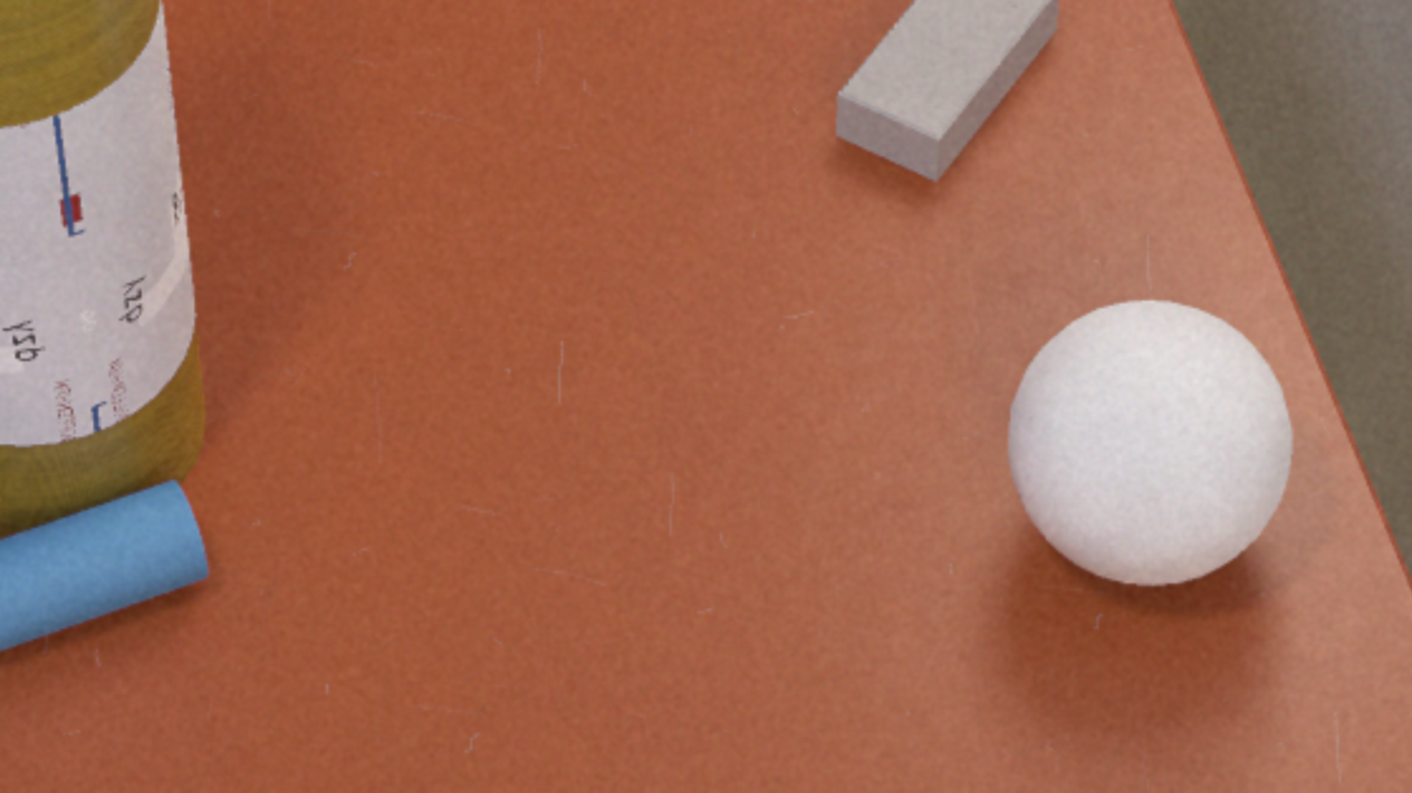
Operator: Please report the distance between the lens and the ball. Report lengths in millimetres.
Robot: 1199 mm
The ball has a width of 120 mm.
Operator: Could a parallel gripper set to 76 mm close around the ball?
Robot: no
